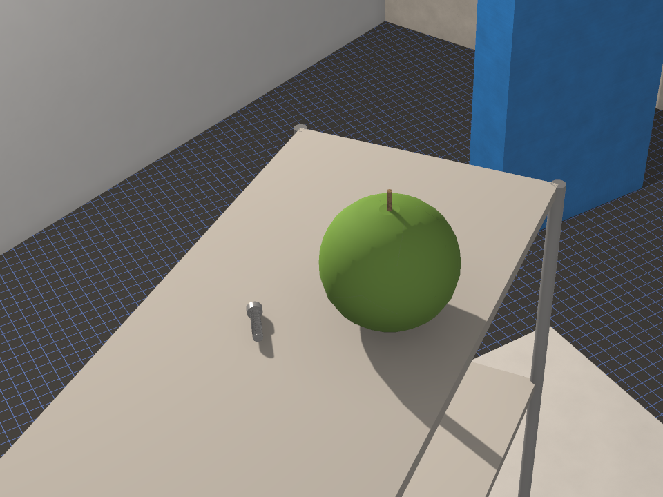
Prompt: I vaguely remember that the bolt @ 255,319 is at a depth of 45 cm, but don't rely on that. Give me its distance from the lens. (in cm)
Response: About 52.3 cm from the camera.

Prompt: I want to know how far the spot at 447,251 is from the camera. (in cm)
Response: Somewhere near 49.4 cm.

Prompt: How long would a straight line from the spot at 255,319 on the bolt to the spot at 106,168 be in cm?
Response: approx 279.9 cm

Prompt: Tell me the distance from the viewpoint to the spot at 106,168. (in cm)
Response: About 323.9 cm.

